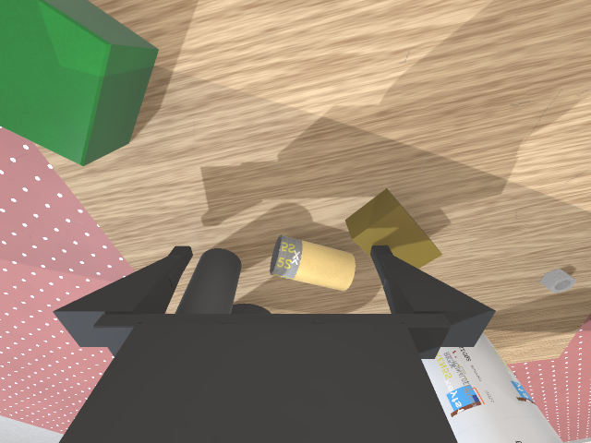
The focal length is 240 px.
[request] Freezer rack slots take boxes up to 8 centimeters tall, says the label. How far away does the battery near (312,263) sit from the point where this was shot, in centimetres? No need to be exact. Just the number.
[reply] 15
